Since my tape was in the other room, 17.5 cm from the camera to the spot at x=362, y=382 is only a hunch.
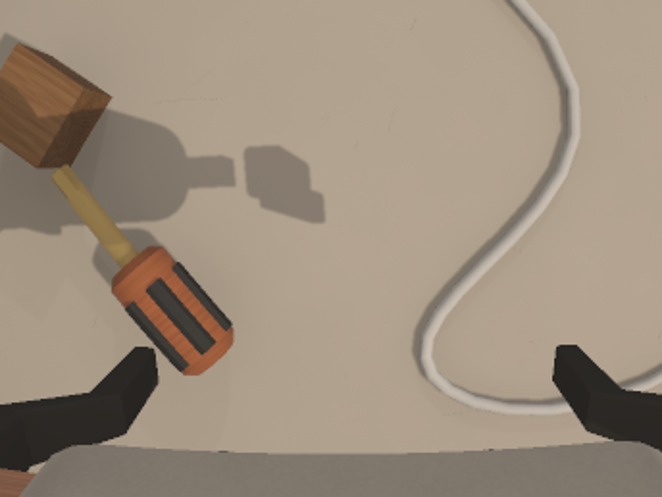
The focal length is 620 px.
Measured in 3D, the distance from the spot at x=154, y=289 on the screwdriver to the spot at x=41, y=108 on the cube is 6.6 cm.
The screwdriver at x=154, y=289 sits 18.5 cm from the camera.
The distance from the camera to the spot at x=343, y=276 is 21.1 cm.
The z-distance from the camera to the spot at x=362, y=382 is 21.7 cm.
